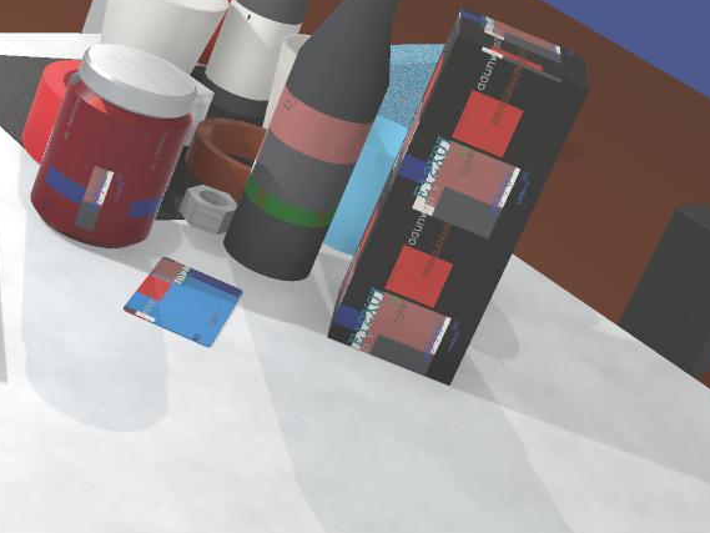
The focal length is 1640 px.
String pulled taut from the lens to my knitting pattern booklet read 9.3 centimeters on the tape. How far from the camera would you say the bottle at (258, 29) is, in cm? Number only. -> 124.7
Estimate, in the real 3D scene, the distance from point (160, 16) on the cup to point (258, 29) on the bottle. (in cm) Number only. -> 9.6
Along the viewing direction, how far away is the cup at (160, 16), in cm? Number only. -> 117.7
